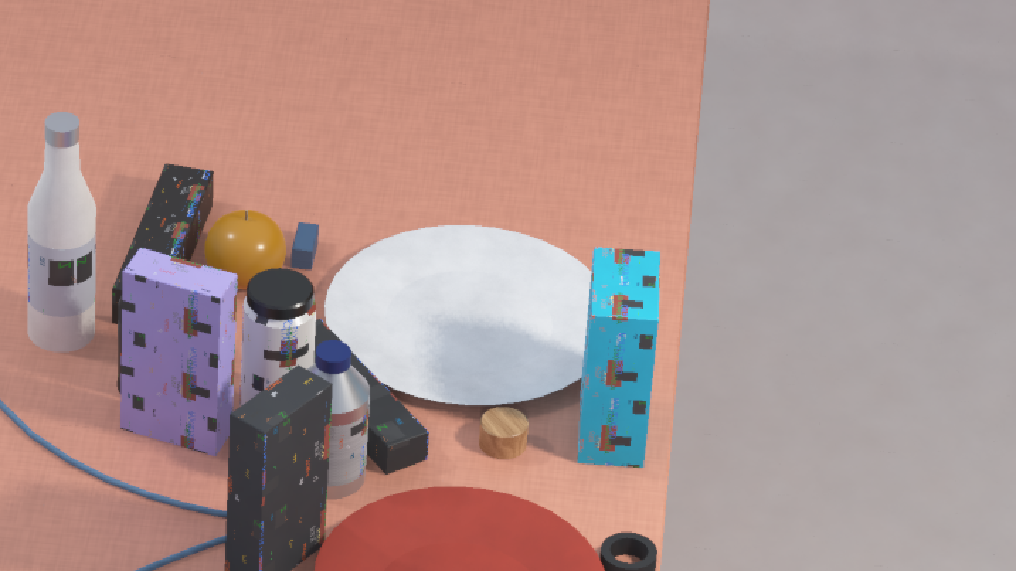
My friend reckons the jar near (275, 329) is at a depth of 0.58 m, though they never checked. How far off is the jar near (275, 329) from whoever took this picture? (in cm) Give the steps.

True size ≈ 6.1 cm
Opposite edges: (243, 336), (314, 338)
Apparent size = sqrt((314 - 243)^2 + (338 - 336)^2) = 71 px
Focal length ≈ 4950 px
Depth = focal length * true size / apparent size = 4950 * 6.1 / 71 = 425.3 cm
